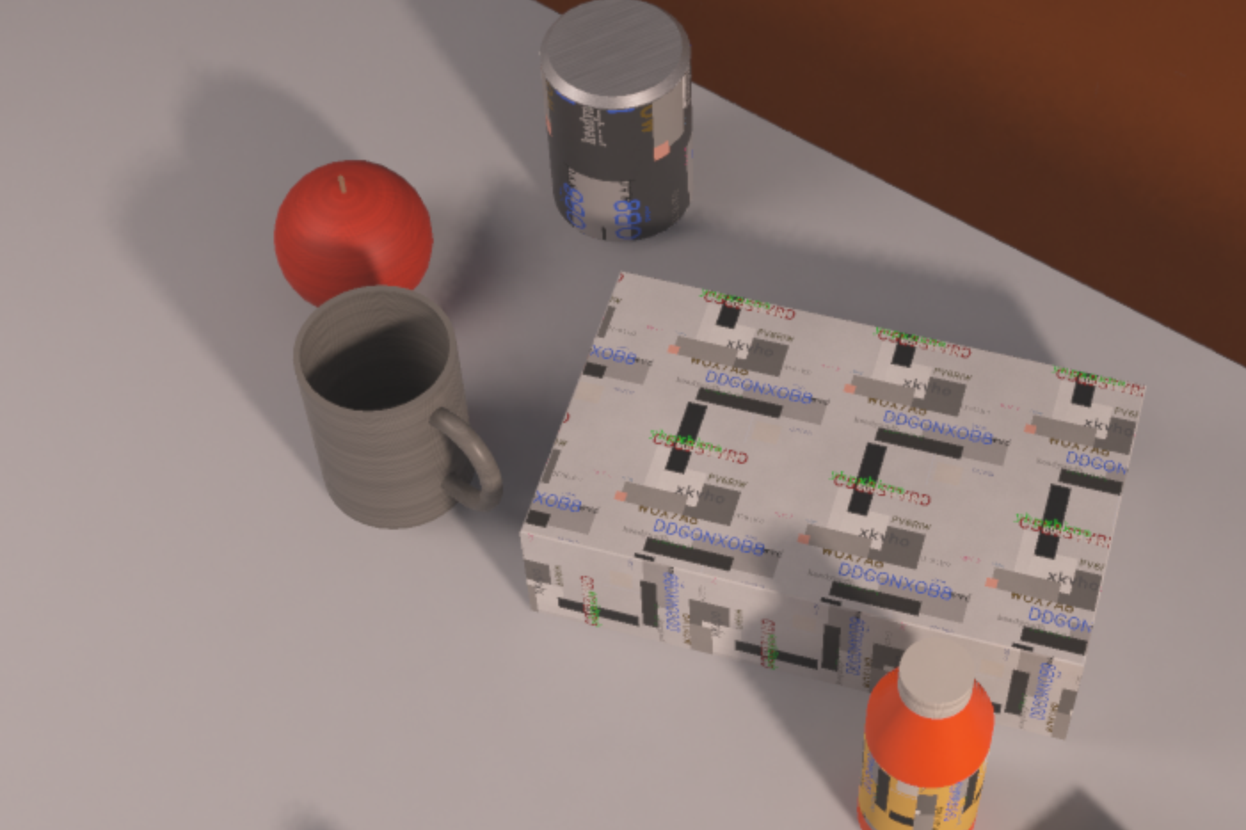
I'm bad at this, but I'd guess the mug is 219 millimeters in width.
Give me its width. 72 millimeters, roughly.
